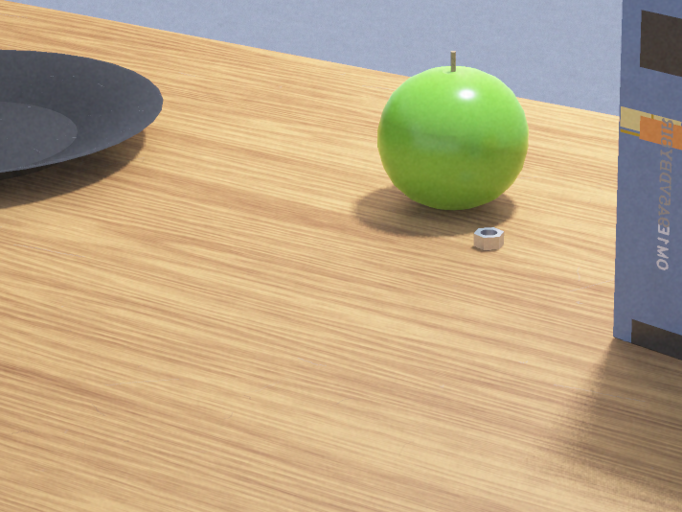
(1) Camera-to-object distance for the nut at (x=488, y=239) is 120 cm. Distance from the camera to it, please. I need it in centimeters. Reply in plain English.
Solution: It's 120 cm, as stated.
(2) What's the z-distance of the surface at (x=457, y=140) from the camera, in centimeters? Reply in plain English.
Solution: That's 121.4 cm.
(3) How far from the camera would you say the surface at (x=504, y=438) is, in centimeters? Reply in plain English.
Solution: The camera is 100.7 cm from the surface at (x=504, y=438).
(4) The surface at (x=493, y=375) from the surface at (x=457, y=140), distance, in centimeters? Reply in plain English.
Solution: It comes to 18.4 cm.
